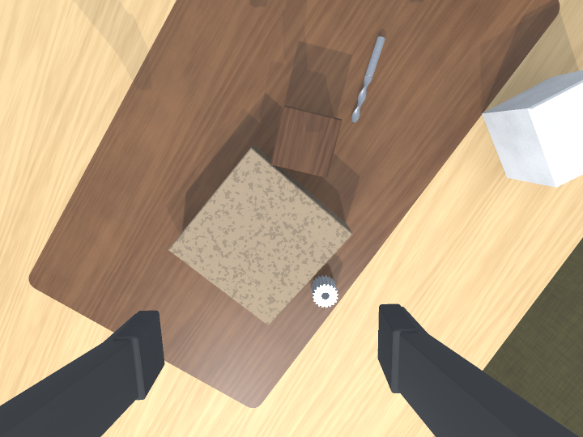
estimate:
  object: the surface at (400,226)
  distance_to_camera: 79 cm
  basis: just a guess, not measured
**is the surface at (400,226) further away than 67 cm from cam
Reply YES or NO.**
NO

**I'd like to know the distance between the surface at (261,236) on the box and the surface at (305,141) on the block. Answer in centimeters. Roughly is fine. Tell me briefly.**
Approximately 8 cm.

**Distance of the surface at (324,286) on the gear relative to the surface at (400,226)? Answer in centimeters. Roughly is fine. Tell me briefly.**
Estimated: 8 cm.

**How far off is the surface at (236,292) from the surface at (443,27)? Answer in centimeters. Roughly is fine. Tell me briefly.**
Straight line: 25 cm.

